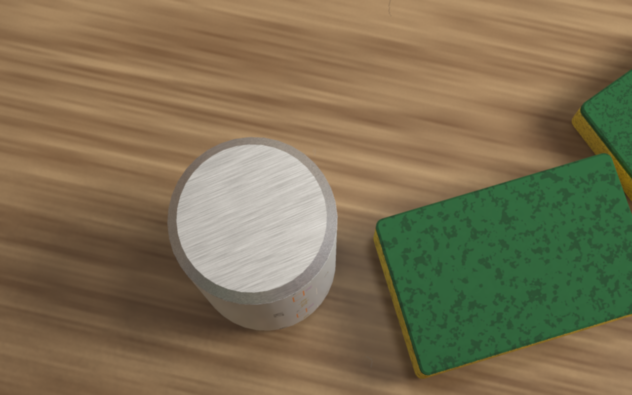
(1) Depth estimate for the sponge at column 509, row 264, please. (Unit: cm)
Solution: 56 centimetres
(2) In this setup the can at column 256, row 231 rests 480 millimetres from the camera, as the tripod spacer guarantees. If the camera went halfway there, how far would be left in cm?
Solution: 24 centimetres
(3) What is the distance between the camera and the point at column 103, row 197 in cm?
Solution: 60.8 centimetres
